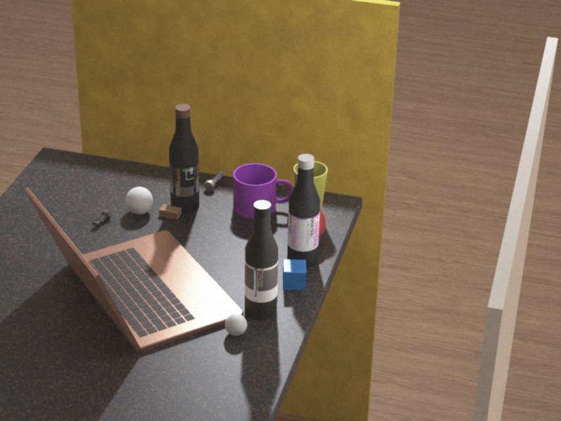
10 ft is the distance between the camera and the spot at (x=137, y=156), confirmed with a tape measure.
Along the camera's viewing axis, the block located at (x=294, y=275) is 7.8 ft out.
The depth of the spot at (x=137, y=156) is 10 ft.
